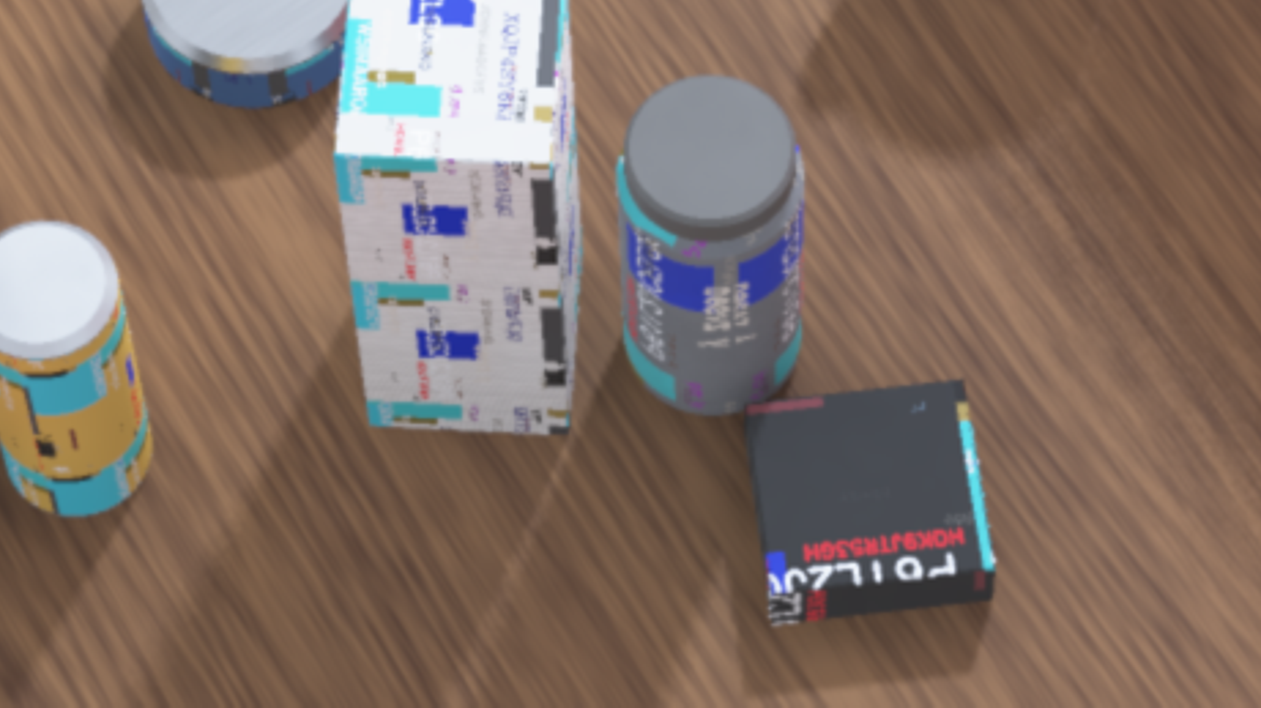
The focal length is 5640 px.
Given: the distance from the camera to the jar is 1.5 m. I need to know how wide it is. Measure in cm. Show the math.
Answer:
Distance from the camera: about 150.0 cm (from the question)
Endpoints: (622, 244), (802, 244)
Size in the image = 802 - 622 = 180 px
Real size = distance from the camera * size in the image / focal length = 150.0 * 180 / 5640 = 4.8 cm
